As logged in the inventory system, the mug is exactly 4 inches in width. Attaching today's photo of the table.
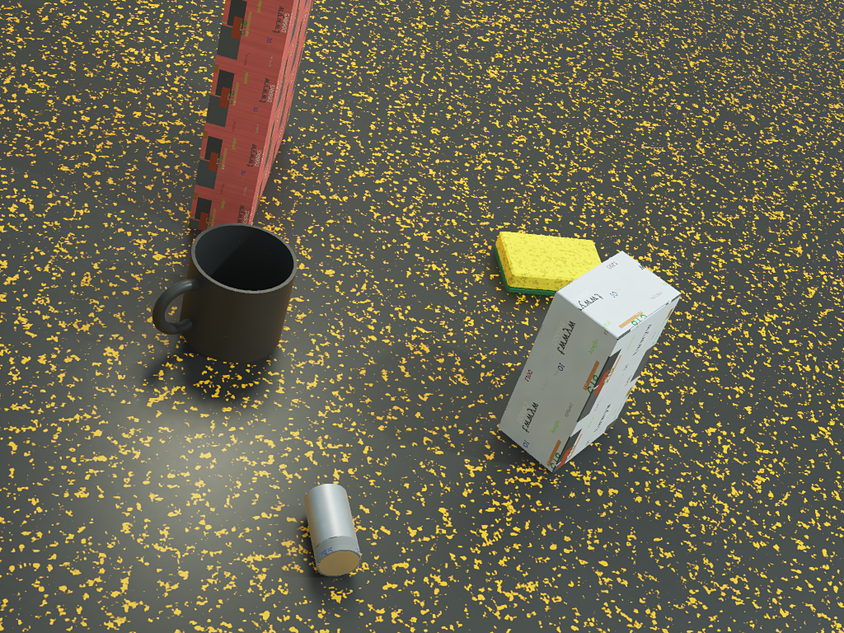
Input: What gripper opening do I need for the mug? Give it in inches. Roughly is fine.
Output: 4 inches
